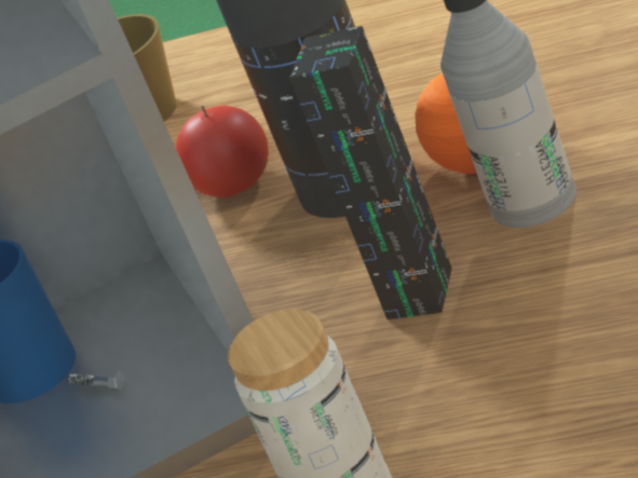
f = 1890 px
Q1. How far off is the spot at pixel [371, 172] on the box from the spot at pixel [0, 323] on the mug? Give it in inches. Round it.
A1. Roughly 11 in in a straight line.

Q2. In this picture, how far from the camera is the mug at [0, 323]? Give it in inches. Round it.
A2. Somewhere near 52 in.

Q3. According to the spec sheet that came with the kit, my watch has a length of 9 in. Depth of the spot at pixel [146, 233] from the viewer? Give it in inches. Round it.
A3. Maybe 56 in.

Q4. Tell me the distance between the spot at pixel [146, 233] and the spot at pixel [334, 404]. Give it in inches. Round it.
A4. Approximately 16 in.

